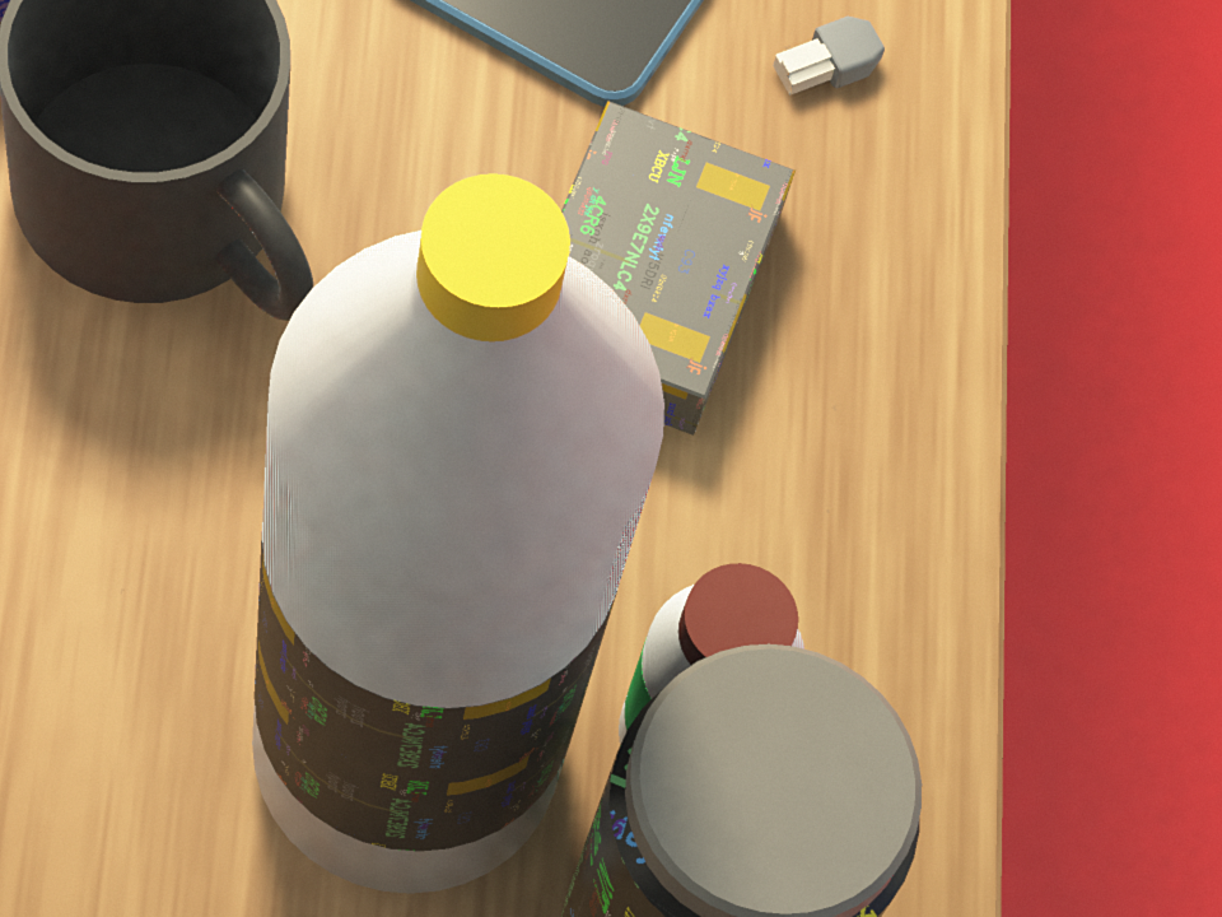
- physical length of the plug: 0.034 m
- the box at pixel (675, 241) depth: 1 m
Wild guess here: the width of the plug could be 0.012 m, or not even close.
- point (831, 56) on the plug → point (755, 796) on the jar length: 0.322 m
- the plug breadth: 0.019 m
